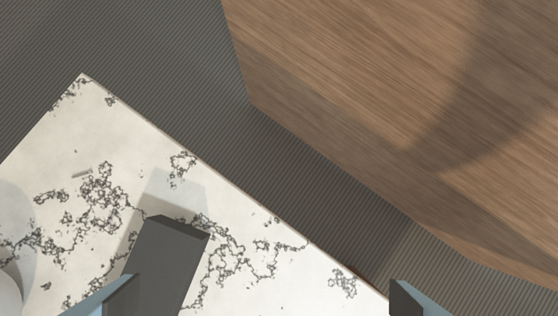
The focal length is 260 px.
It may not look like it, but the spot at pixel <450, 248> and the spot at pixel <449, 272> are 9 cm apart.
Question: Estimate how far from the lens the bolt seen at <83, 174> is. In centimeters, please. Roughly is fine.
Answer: 31 cm

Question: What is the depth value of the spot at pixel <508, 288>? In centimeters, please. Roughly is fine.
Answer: 100 cm

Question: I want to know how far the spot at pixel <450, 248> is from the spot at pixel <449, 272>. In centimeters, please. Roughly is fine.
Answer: 9 cm

